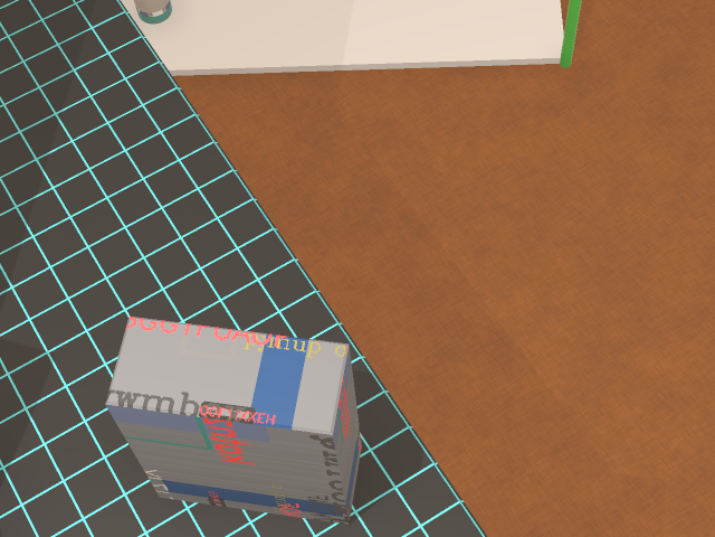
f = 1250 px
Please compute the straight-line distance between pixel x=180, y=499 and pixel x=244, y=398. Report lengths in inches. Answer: Around 3.8 in, point to point.
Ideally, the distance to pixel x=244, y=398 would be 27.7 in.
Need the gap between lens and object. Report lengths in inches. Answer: 14.9 in, roughly.
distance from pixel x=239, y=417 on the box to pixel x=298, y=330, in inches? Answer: About 4.6 in, straight-line.
